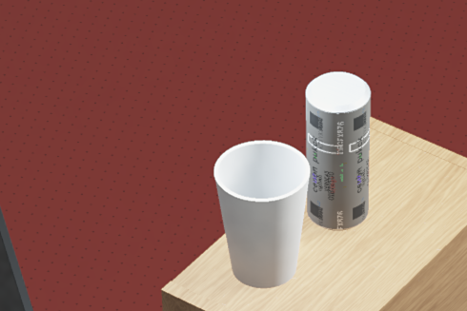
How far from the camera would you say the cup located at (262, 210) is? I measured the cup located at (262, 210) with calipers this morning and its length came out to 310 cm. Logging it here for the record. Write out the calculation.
310 cm can't be right, so I'll go by the picture.
Real span ≈ 12.2 cm
Edges: (262, 141), (262, 287)
Apparent span = 287 − 141 = 146 px
Focal length ≈ 2690 px
Distance from the camera = focal length × real span / apparent span = 2690 × 12.2 / 146 = 224.8 cm
